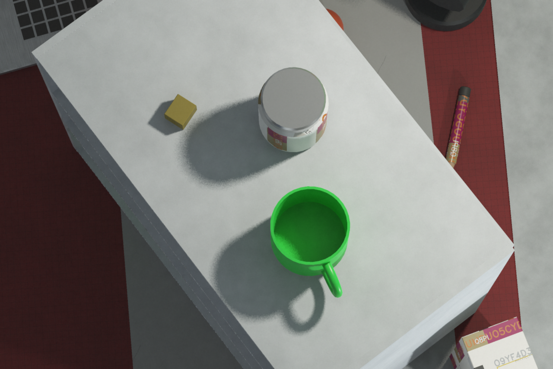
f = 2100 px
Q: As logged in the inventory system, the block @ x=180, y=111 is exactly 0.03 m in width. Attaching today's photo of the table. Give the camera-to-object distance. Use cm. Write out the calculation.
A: Real span = 3.0 cm (as stated)
Endpoints: (170, 104), (190, 118)
Span in the image = sqrt((190 - 170)^2 + (118 - 104)^2) = 24 px
Distance = focal length * real span / span in the image = 2100 * 3.0 / 24 = 262.5 cm
